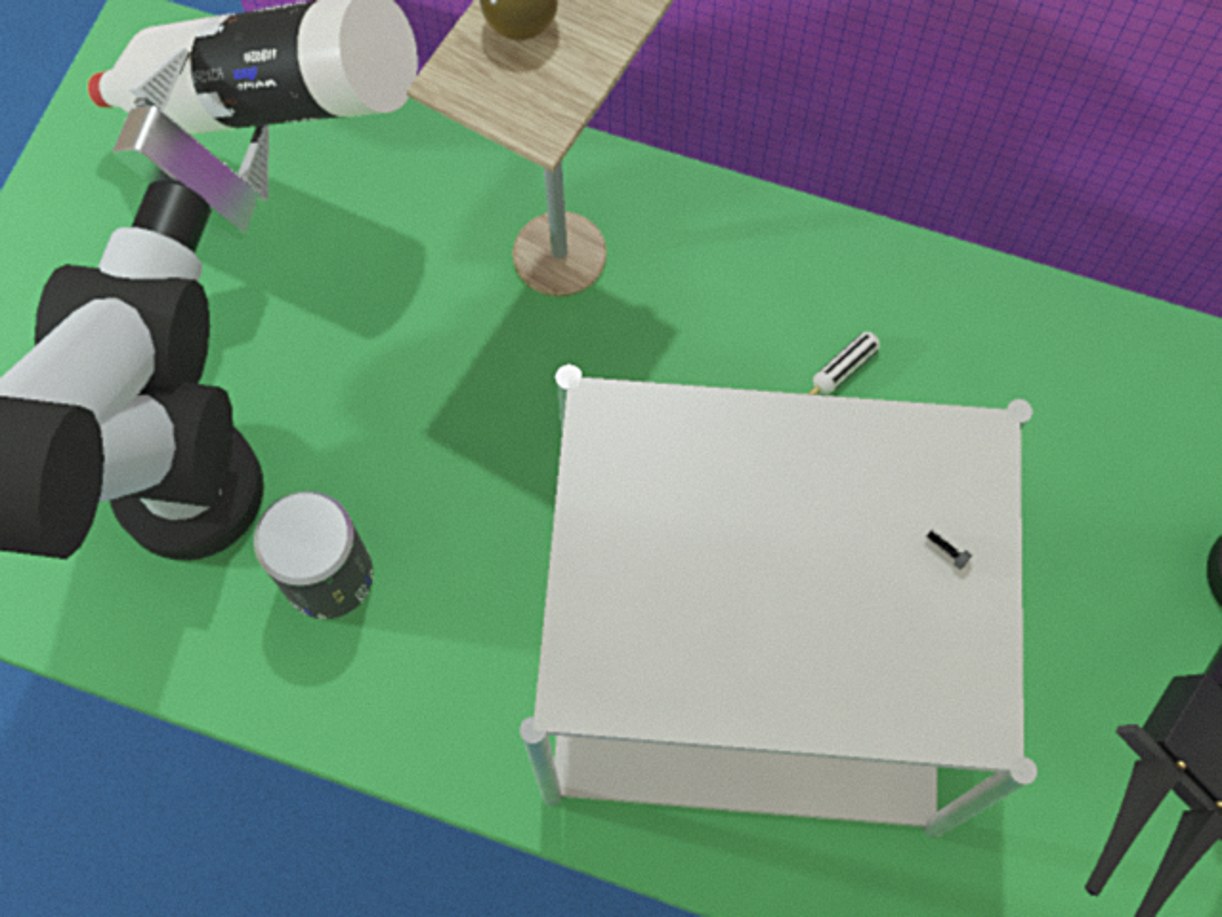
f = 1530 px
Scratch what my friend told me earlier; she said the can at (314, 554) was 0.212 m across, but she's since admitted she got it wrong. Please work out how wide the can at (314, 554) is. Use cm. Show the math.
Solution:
Distance ≈ 113.3 cm
Edge pixels: (274, 581), (354, 528)
Apparent span = √((354 - 274)² + (581 - 528)²) = 96 px
True span = distance · apparent span / focal length = 113.3 · 96 / 1530 = 7.1 cm
